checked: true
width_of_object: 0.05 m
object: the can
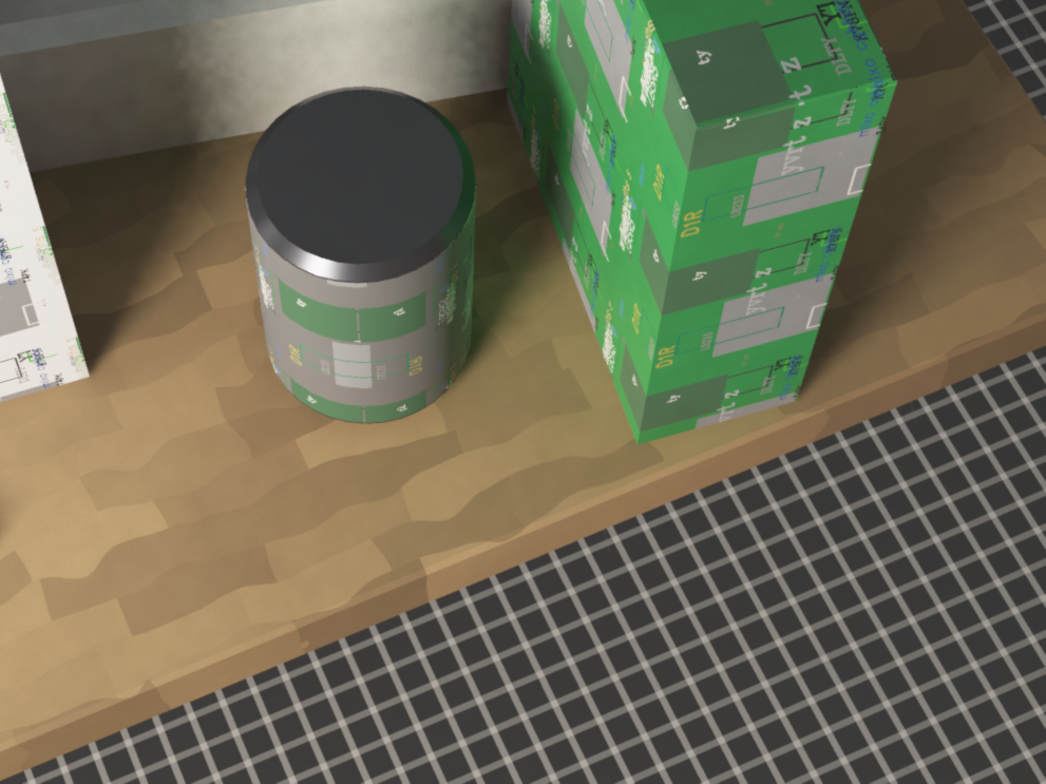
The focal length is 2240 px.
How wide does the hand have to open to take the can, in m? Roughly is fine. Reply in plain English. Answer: 0.05 m wide.
